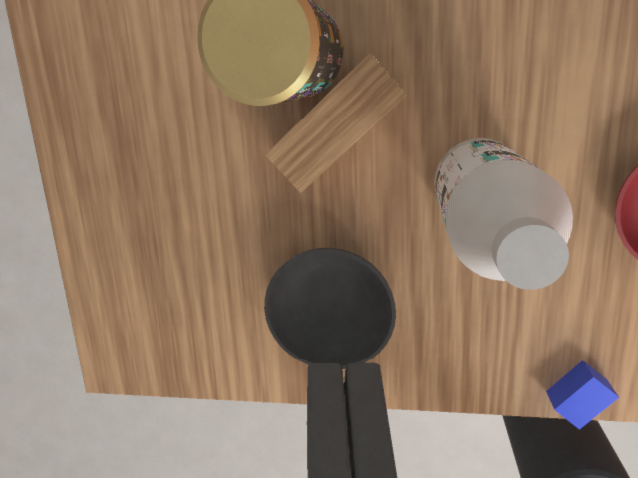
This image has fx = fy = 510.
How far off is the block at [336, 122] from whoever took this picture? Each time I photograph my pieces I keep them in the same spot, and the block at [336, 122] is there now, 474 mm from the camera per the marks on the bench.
474 mm.

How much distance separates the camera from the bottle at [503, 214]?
About 321 mm.

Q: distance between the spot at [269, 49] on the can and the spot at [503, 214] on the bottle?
About 190 mm.

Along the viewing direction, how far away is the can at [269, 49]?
About 351 mm.

